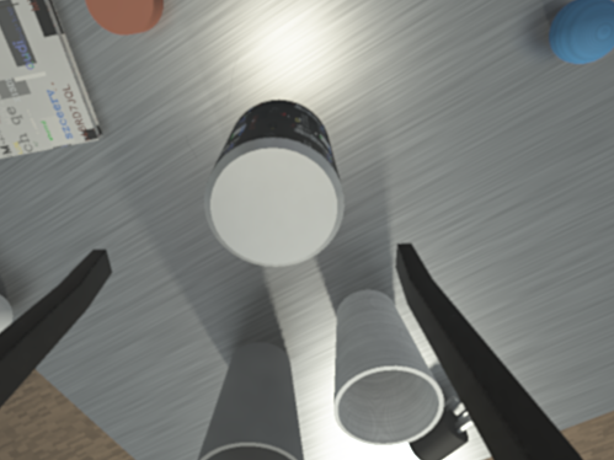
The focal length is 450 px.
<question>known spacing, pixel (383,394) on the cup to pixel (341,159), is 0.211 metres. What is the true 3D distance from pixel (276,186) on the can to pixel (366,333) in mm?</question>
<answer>I get 174 mm.</answer>
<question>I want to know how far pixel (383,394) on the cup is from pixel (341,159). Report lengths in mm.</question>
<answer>From what you told me, 211 mm.</answer>
